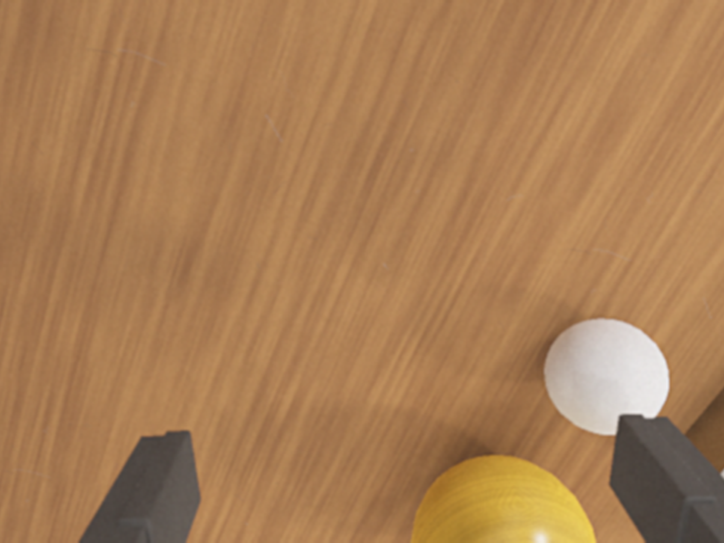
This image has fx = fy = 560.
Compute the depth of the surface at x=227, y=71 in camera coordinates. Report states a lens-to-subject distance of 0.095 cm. Roughly 17.7 cm. The 0.095 cm figure must have the wrong number or unit.
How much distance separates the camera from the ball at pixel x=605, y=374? ~17.8 cm
